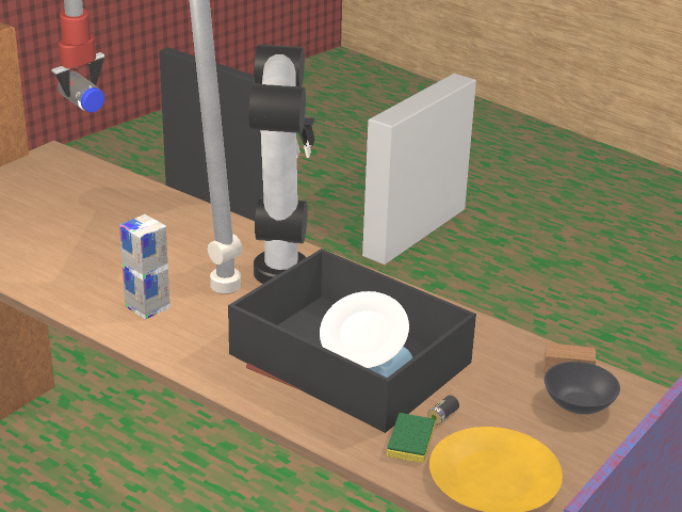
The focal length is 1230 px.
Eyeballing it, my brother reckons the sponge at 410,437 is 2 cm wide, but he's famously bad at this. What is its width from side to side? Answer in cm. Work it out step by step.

Distance from the camera ≈ 229.0 cm
Opposite edges: (392, 434), (430, 441)
Size in pixels = √((430 − 392)² + (441 − 434)²) = 39 px
Physical size = distance from the camera × size in pixels / focal length = 229.0 × 39 / 1230 = 7.3 cm
